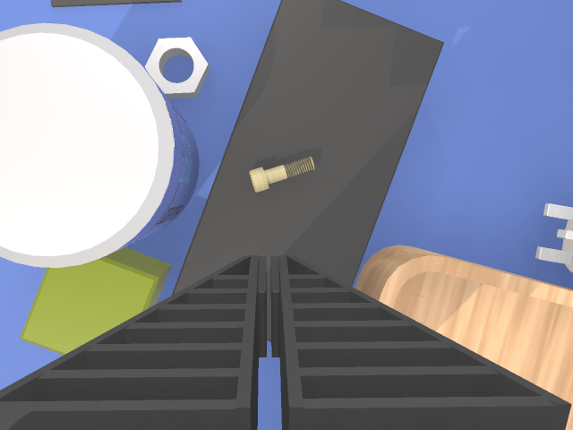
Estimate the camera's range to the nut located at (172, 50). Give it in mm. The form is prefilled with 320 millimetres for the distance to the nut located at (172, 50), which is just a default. about 262 millimetres
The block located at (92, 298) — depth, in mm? about 230 millimetres
